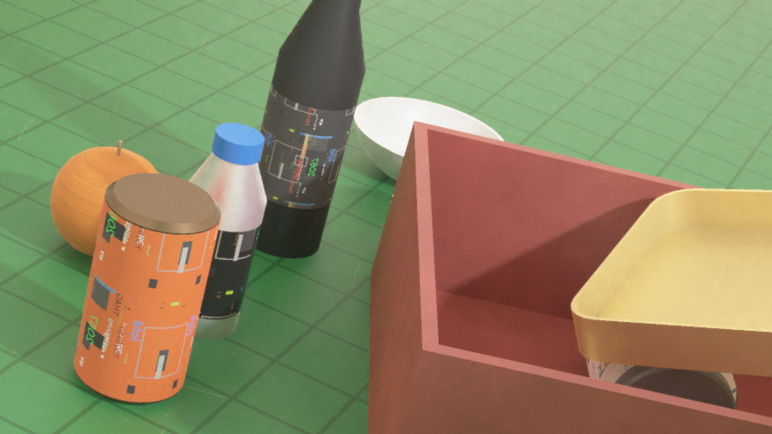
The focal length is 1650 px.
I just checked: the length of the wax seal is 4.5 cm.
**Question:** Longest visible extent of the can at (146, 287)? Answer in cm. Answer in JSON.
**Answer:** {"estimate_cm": 13.3}

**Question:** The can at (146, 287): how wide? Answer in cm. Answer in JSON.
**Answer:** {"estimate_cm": 6.5}

